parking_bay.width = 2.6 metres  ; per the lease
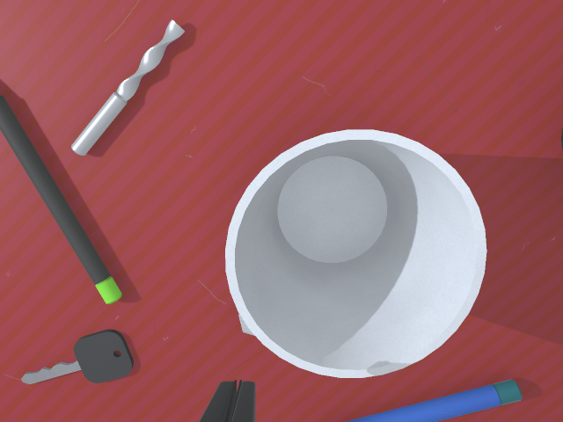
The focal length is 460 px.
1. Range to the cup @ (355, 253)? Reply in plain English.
The distance from the camera to the cup @ (355, 253) is 0.221 metres.
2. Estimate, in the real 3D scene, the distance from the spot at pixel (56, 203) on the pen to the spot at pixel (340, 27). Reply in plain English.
The spot at pixel (56, 203) on the pen and the spot at pixel (340, 27) are 0.151 metres apart.
